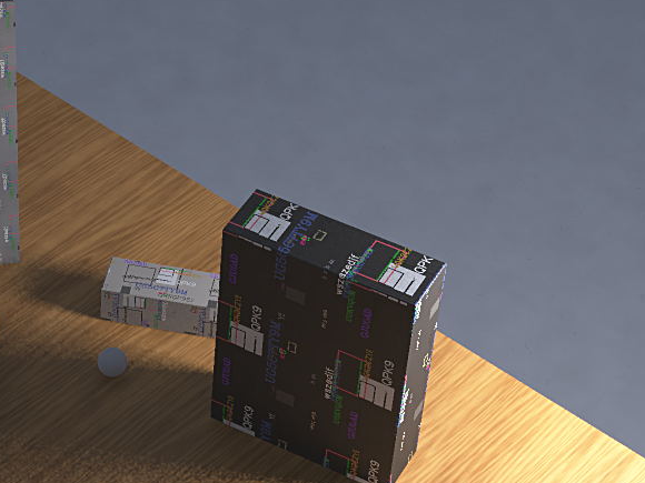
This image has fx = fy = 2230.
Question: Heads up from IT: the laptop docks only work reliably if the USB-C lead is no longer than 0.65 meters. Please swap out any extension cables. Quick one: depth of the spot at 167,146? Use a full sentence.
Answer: The z-distance from the camera to the spot at 167,146 is 3.22 meters.

